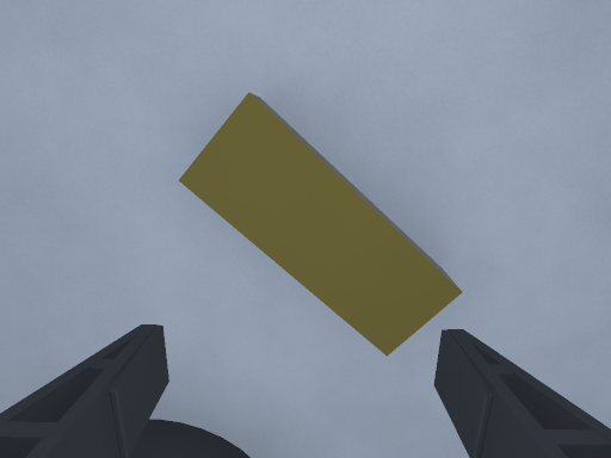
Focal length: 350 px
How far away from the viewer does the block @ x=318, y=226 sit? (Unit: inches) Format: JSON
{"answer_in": 4.1}
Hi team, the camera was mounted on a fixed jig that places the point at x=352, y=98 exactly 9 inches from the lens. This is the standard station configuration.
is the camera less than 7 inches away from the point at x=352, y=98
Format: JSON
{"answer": false}
